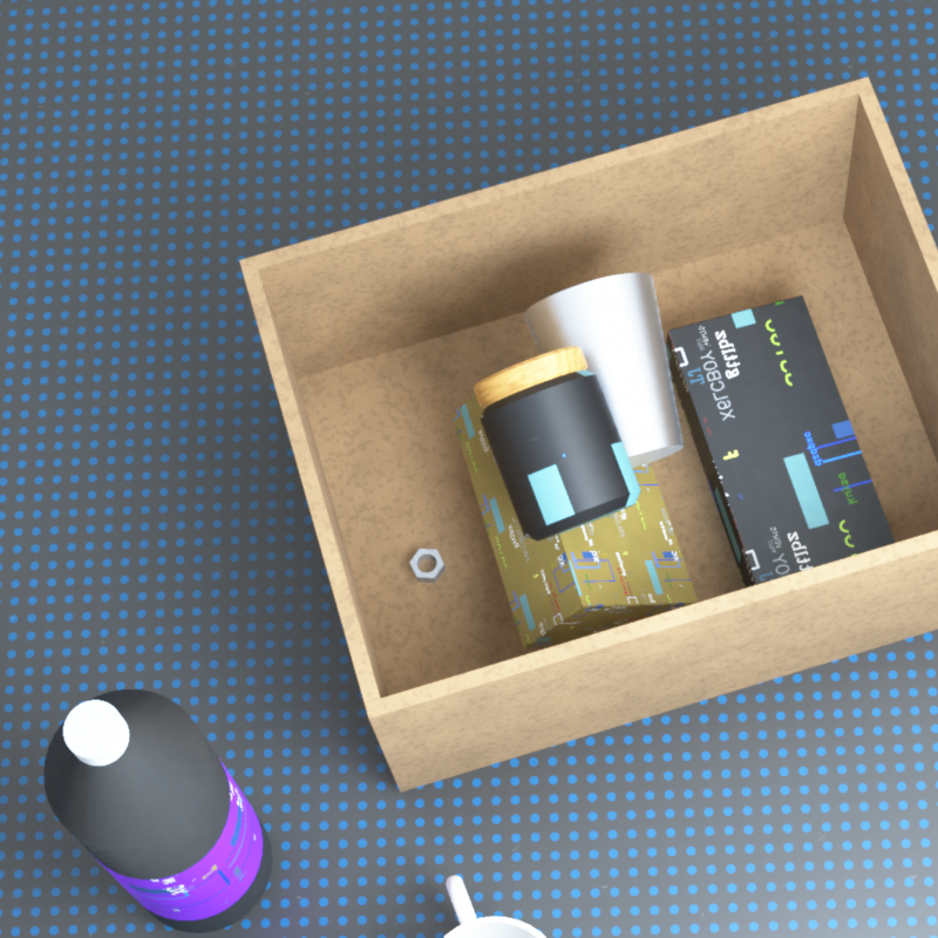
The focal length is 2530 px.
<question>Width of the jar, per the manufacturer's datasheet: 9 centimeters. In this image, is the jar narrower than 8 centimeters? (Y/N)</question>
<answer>N.</answer>
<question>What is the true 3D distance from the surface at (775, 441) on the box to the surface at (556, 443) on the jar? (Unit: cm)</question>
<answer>I get 25 centimeters.</answer>
